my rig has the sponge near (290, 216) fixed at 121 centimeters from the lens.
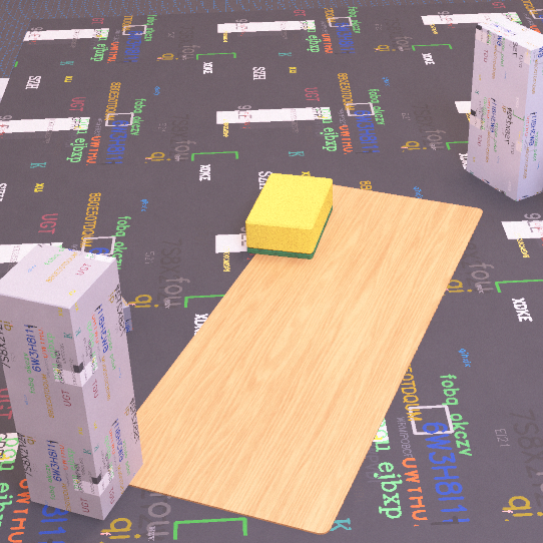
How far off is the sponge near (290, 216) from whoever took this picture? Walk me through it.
Distance ≈ 121.0 cm (from the question)
So the depth is 121.0 cm.
